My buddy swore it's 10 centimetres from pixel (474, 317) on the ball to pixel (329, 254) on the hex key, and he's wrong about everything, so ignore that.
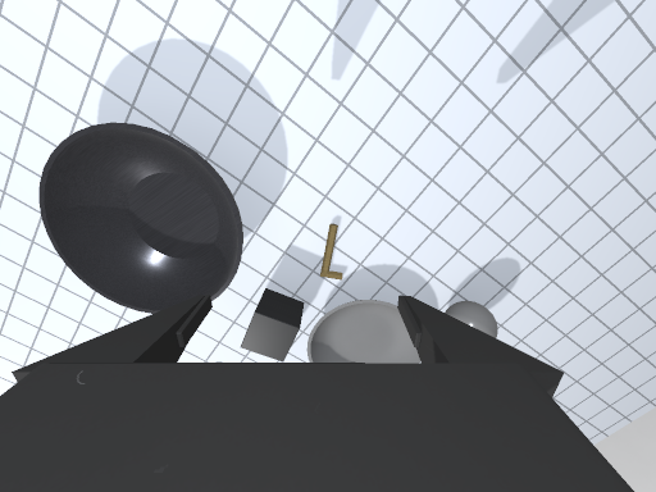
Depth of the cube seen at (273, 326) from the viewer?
roughly 19.3 centimetres
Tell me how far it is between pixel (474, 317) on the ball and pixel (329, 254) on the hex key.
roughly 12 centimetres
